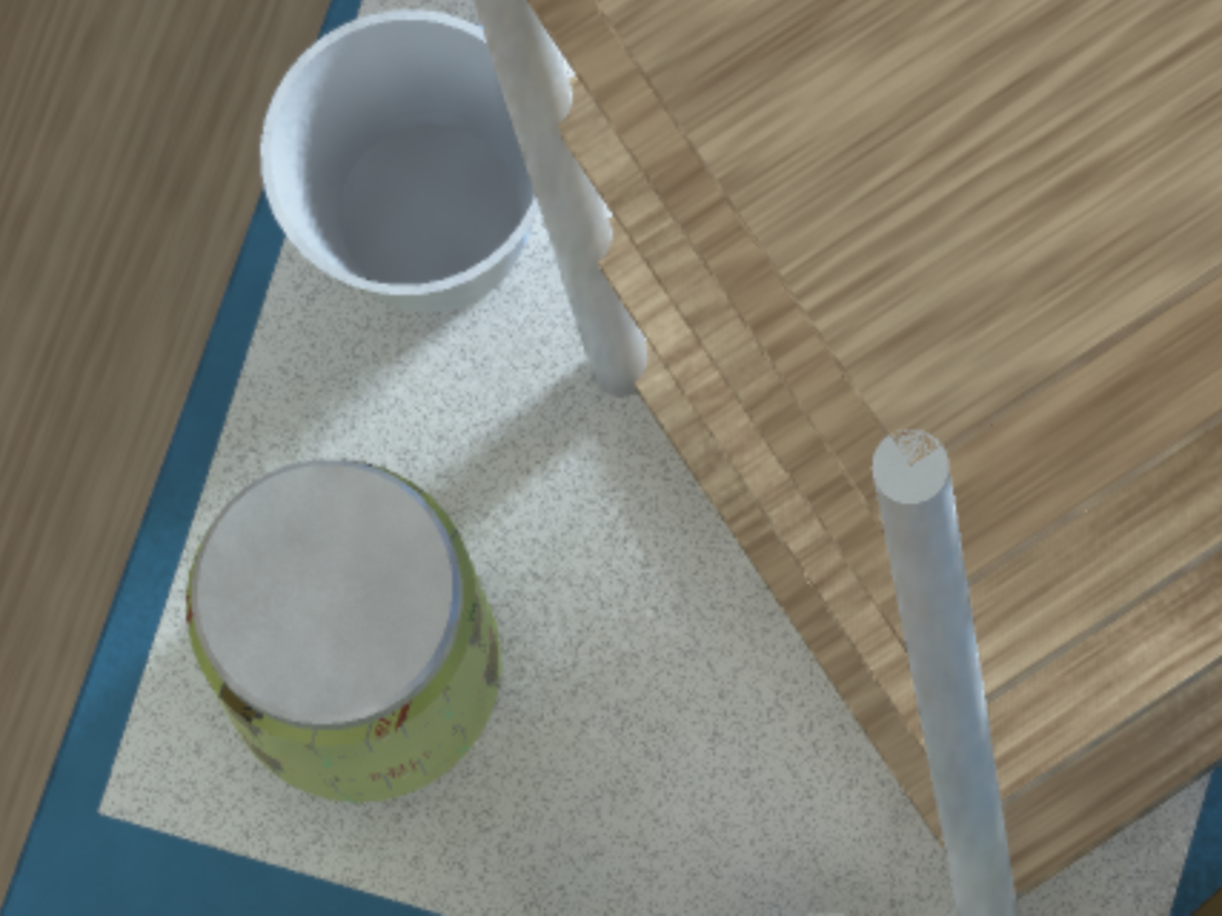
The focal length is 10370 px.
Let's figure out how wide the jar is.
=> 0.08 m.
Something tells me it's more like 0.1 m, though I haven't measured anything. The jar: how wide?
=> 0.08 m.
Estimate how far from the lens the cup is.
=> 3.21 m.
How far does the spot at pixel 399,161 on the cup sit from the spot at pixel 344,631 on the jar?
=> 0.21 m.
